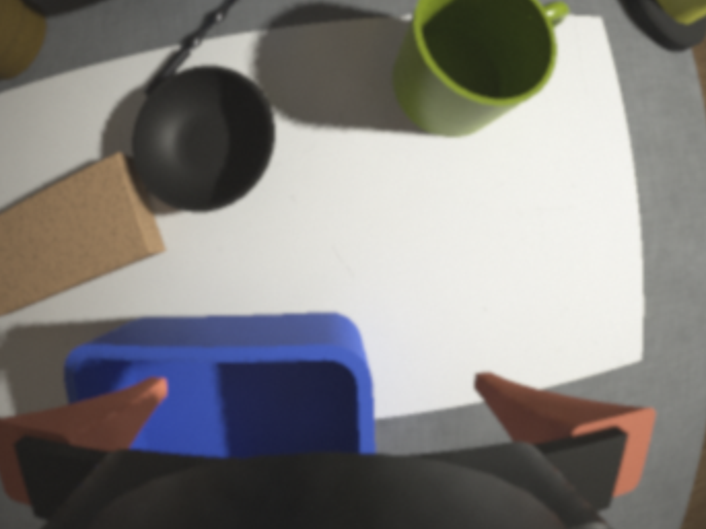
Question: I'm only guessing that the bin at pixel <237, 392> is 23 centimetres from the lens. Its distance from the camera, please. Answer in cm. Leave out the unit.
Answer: 27.5

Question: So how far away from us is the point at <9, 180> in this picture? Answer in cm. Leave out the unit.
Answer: 25.6

